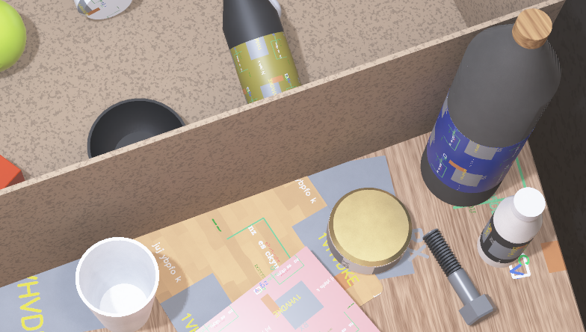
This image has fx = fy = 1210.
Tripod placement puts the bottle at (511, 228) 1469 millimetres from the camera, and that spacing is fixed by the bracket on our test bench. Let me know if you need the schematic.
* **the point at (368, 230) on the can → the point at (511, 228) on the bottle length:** 184 millimetres
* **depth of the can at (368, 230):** 1541 millimetres
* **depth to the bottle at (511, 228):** 1469 millimetres
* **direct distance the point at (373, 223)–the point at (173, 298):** 272 millimetres
